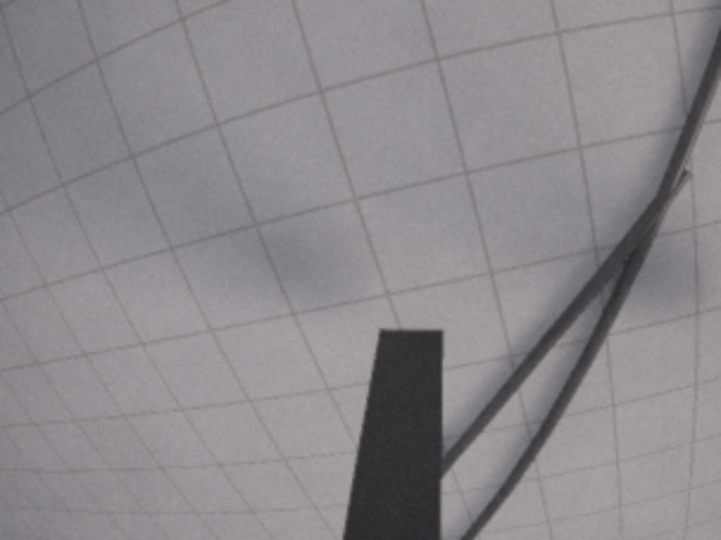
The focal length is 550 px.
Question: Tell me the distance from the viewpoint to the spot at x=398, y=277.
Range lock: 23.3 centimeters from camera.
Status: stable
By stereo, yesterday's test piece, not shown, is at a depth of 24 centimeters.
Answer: Depth: 23.3 centimeters.

